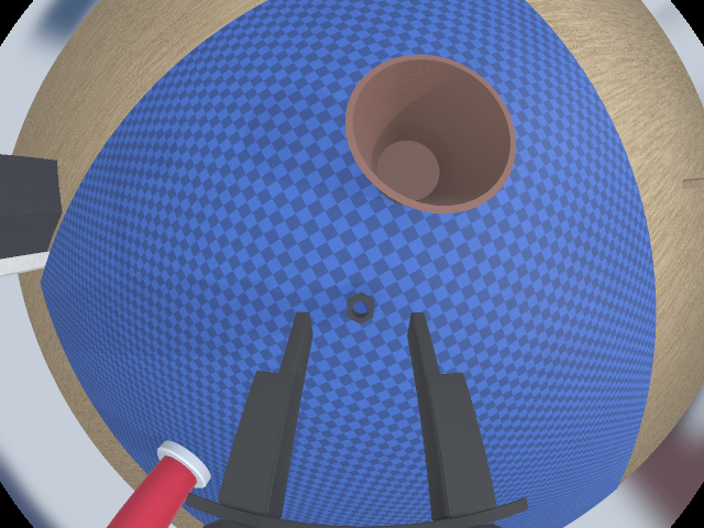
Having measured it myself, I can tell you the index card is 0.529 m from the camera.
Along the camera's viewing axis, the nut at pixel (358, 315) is 0.189 m out.
